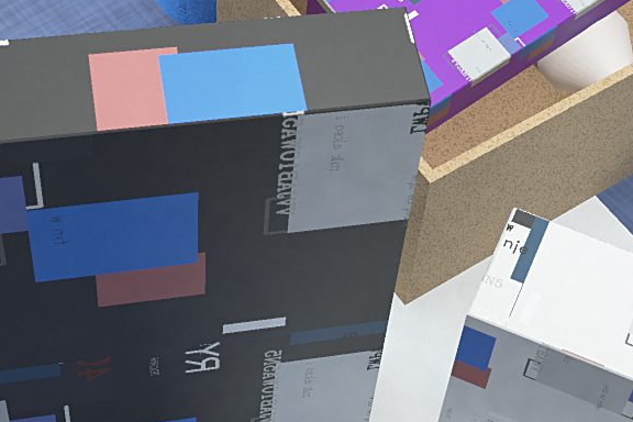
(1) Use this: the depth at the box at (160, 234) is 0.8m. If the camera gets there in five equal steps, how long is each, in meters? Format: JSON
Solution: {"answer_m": 0.16}
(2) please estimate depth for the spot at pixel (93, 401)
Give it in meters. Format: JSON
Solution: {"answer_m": 0.93}
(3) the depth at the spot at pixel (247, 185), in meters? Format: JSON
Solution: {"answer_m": 0.778}
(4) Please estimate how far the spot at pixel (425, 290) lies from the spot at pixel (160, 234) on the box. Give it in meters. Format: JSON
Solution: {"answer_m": 0.333}
